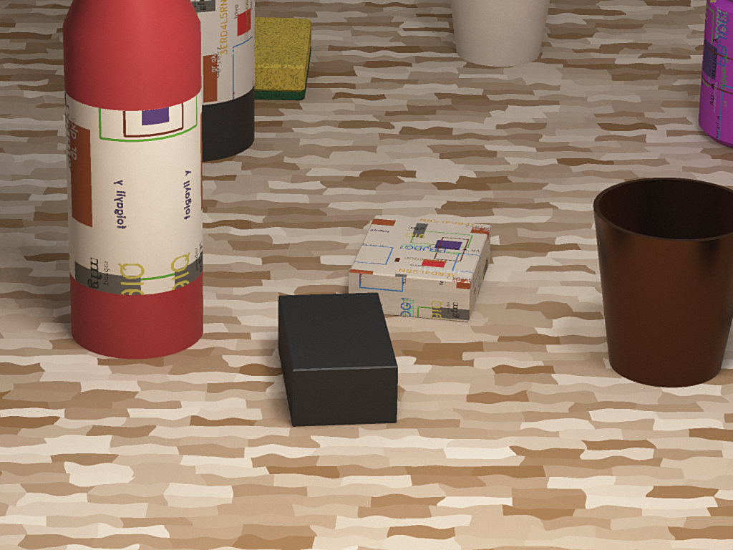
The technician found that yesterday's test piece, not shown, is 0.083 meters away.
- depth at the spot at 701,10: 2.2 meters
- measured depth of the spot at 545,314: 1.7 meters
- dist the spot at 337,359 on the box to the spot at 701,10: 0.7 meters
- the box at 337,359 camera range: 1.5 meters
